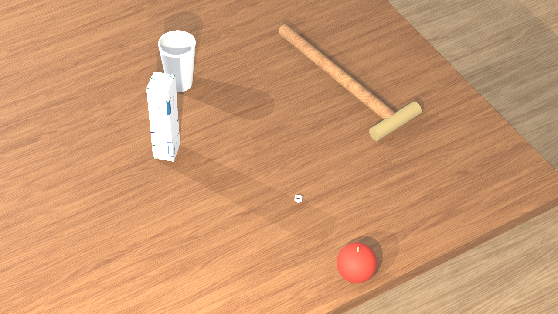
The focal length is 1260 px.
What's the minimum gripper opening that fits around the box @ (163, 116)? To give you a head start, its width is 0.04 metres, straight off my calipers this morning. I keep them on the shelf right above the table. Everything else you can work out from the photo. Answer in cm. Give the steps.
Real size ≈ 4.0 cm (as stated)
Answer: 4.0 cm
